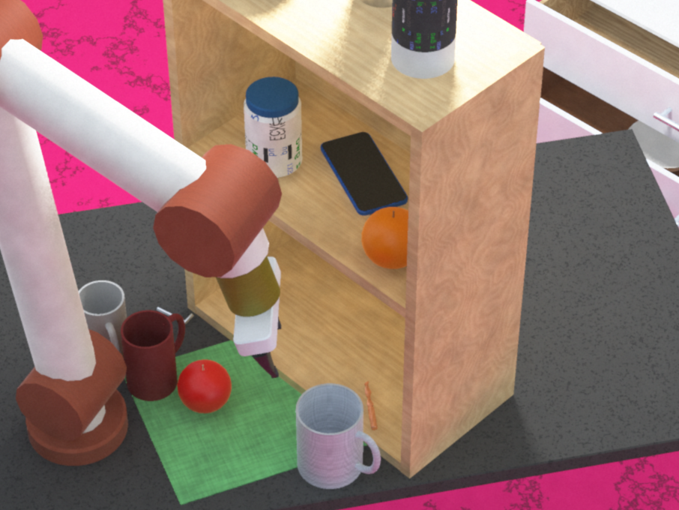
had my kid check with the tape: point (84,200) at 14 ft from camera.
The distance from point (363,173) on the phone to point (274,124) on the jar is 0.5 ft.
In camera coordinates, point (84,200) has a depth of 14 ft.
